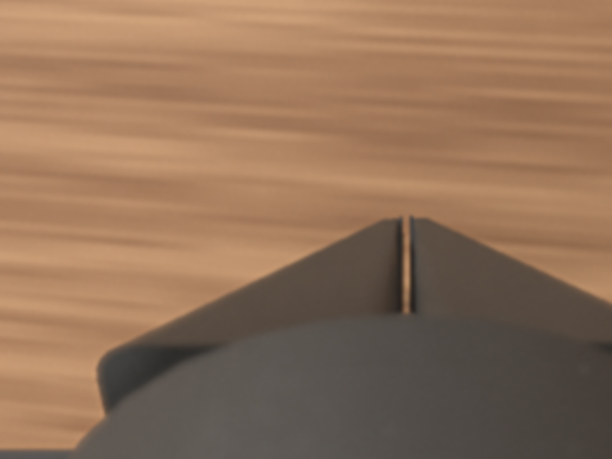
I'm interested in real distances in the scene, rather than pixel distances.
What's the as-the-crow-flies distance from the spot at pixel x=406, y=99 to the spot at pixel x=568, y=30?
2.7 centimeters
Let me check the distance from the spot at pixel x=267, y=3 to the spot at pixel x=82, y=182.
4.2 centimeters
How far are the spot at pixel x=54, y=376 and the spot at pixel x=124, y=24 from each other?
5.8 centimeters
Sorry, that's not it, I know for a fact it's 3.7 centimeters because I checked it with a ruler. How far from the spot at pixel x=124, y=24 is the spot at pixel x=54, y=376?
3.7 centimeters
